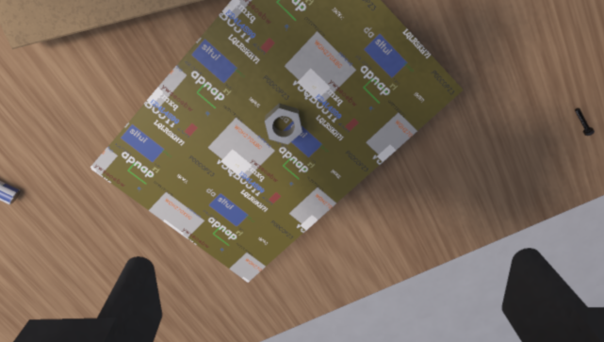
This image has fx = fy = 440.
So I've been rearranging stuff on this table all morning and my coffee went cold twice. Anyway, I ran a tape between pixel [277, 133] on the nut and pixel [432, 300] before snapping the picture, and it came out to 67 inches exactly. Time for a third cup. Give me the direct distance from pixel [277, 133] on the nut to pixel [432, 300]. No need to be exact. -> 67 inches.
